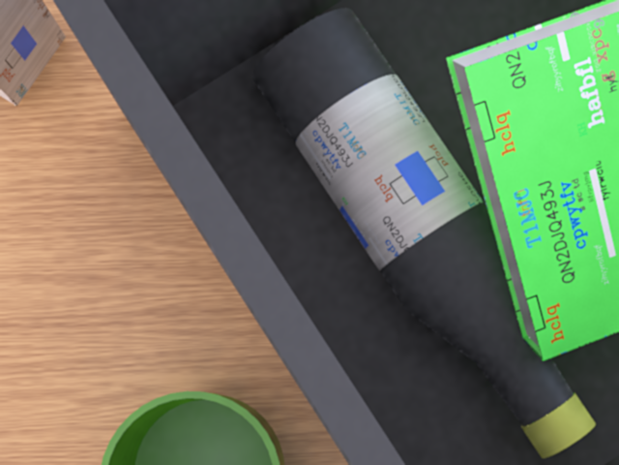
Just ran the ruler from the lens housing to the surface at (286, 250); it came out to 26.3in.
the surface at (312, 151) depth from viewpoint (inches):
24.6
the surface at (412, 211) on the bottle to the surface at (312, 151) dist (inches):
2.6
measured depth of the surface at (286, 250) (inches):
26.3
